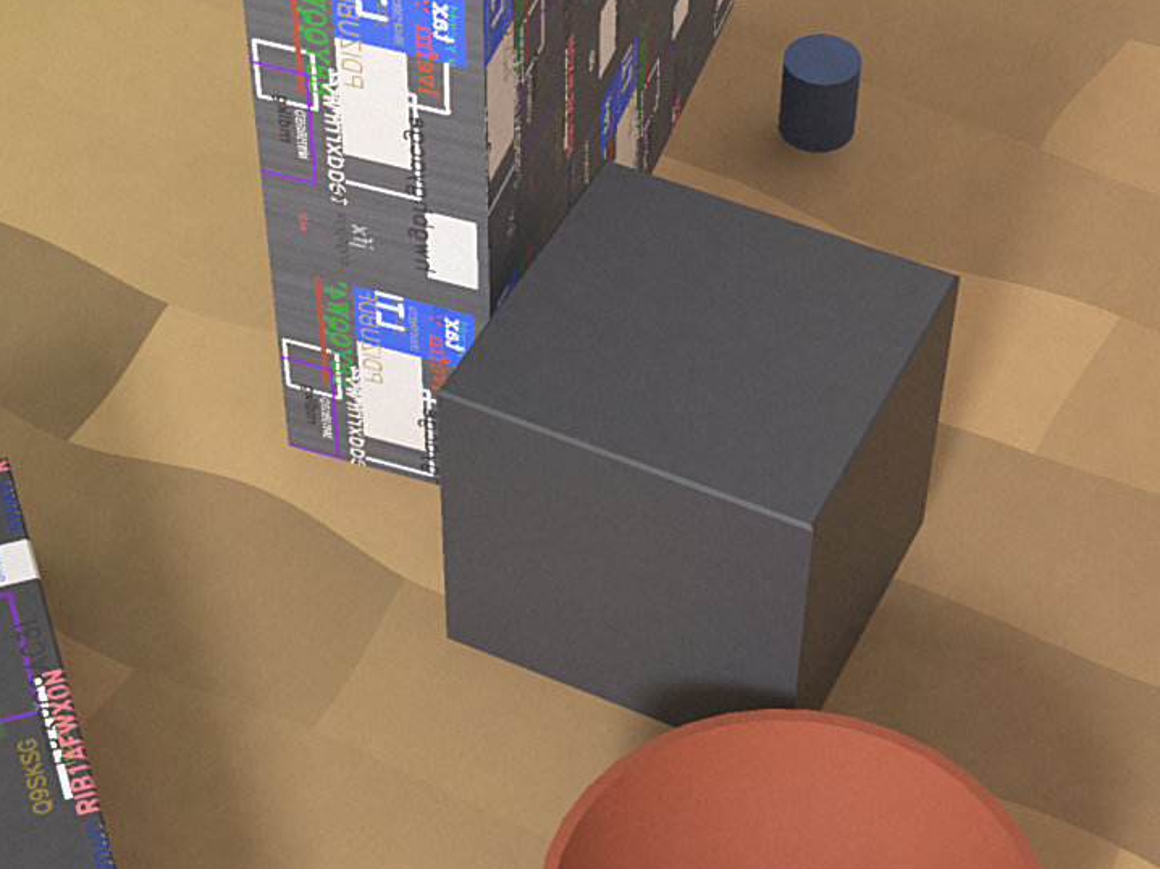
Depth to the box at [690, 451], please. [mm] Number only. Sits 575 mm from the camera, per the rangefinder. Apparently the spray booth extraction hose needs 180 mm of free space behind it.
575

